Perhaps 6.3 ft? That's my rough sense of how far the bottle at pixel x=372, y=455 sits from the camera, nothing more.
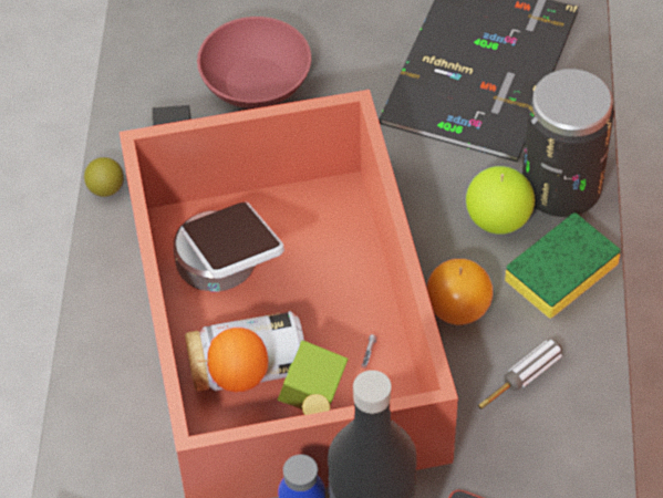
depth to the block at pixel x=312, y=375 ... 5.8 ft
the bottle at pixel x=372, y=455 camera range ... 5.1 ft
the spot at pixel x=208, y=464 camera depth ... 5.6 ft
